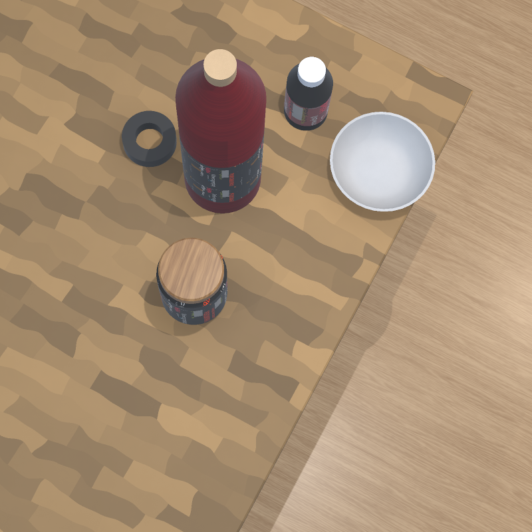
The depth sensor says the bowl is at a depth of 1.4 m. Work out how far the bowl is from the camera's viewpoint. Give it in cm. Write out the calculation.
Distance from the camera ~ 140.0 cm (your figure)
There's nothing to calculate: the depth is 140.0 cm.
